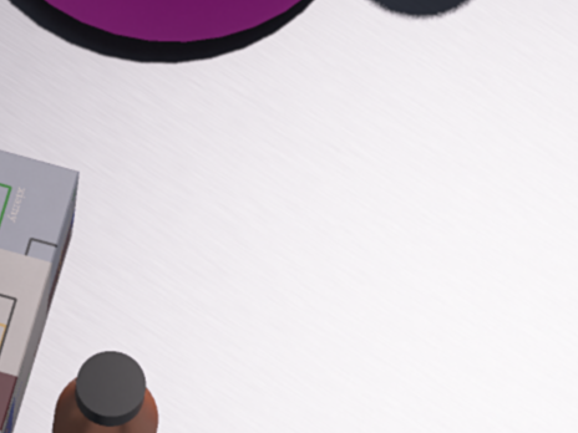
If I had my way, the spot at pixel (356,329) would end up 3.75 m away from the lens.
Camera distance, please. Its depth is about 2.69 m.
